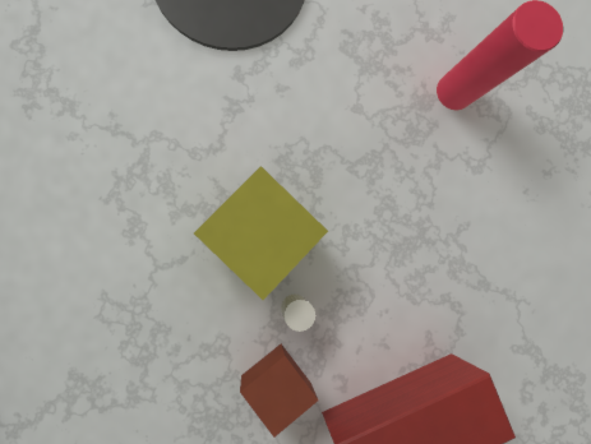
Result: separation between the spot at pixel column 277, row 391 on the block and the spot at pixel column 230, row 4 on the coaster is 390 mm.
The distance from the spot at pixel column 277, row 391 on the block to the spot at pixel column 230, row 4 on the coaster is 390 mm.
